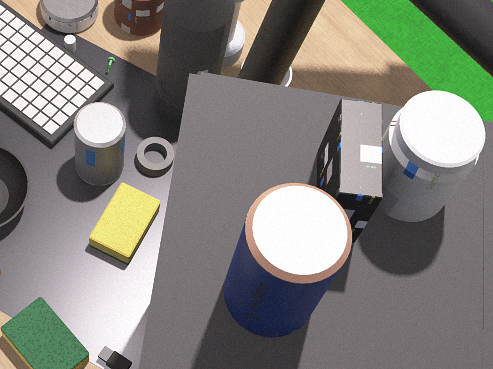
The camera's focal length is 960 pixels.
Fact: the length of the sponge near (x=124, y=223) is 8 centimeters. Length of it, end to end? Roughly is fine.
8 centimeters
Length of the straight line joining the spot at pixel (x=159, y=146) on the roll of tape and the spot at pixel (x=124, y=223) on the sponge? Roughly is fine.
roughly 11 centimeters
